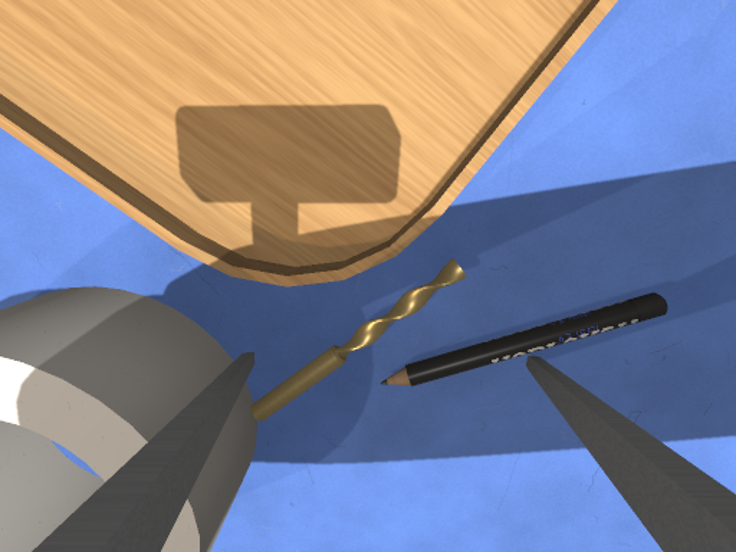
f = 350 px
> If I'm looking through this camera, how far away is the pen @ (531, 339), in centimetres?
12.3
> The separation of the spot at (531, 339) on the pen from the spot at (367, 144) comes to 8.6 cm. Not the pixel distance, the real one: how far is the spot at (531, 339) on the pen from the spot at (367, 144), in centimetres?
8.6
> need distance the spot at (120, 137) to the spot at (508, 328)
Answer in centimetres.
14.7
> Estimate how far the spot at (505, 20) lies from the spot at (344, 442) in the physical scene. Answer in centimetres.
15.7
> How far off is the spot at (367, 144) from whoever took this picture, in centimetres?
11
